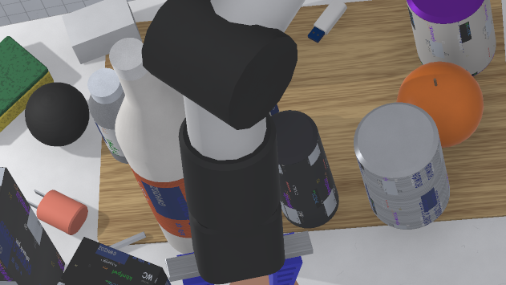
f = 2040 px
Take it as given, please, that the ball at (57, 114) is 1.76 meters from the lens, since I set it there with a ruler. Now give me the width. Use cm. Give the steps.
Depth = 176.0 cm (from the question)
Opposite edges: (25, 114), (88, 114)
Size in the image = 88 - 25 = 63 px
Actual size = depth * size in the image / focal length = 176.0 * 63 / 2040 = 5.4 cm
